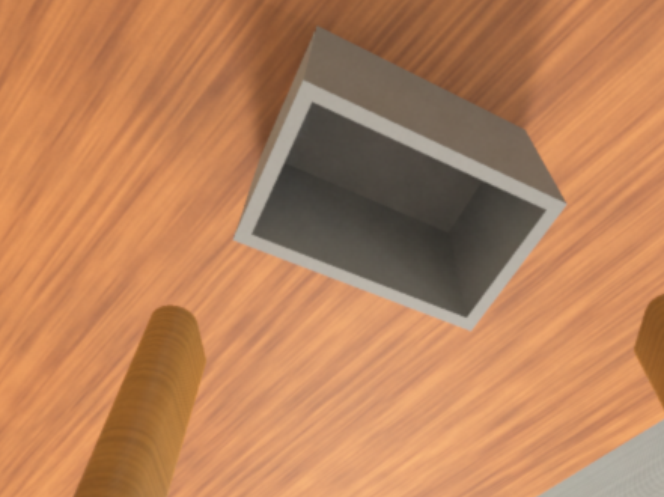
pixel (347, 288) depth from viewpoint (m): 0.291
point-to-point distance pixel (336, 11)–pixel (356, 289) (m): 0.127
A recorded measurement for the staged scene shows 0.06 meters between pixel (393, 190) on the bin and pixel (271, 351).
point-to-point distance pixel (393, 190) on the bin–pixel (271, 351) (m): 0.06
